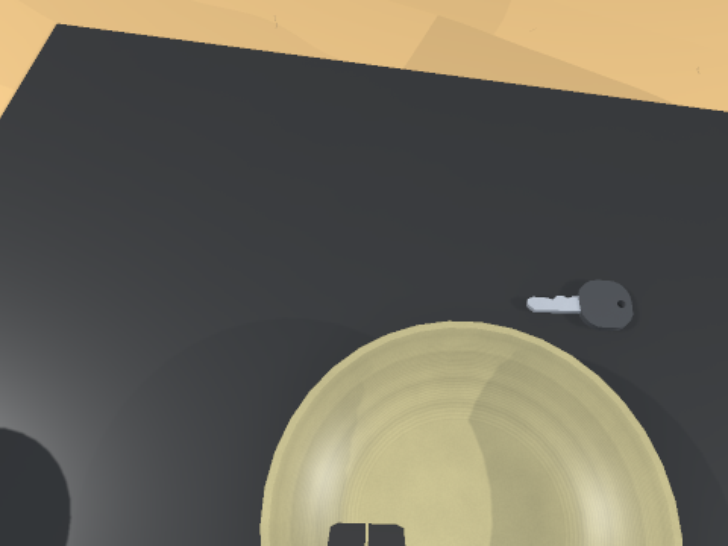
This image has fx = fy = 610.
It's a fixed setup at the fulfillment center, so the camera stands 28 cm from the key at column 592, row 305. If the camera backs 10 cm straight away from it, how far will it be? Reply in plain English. It works out to 38 cm.
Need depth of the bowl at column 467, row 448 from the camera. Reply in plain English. The bowl at column 467, row 448 has a depth from the camera of 25 cm.
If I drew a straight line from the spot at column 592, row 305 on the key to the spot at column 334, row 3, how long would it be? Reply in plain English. A string stretched from the spot at column 592, row 305 on the key to the spot at column 334, row 3 would measure 24.7 cm.
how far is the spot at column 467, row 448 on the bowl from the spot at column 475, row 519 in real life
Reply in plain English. The direct distance between the spot at column 467, row 448 on the bowl and the spot at column 475, row 519 works out to 2.8 cm.
